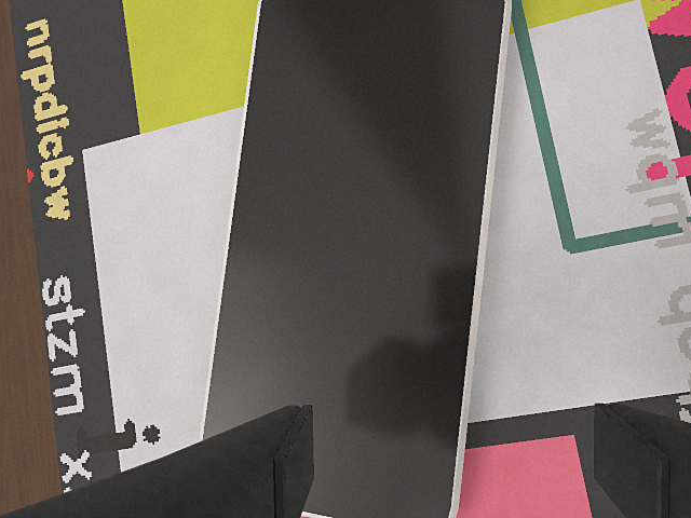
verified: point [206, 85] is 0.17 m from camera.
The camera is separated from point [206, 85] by 0.17 m.
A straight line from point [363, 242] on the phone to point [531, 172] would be 0.05 m long.
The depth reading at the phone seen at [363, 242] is 0.14 m.
